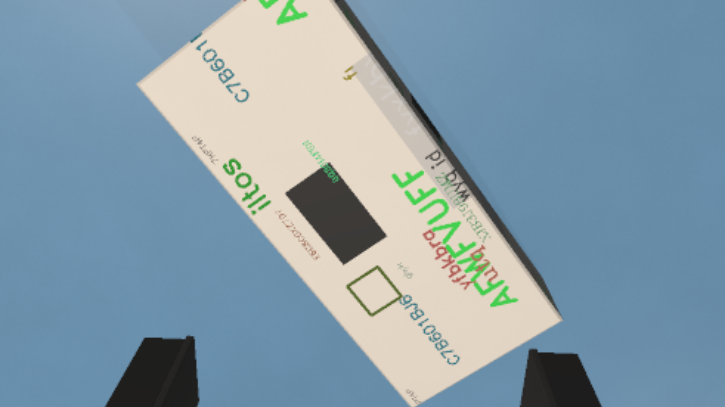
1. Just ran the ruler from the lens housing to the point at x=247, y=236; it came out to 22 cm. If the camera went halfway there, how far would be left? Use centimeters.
11
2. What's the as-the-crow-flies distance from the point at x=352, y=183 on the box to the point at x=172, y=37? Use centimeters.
7.3
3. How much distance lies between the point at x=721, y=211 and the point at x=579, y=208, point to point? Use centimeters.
4.7
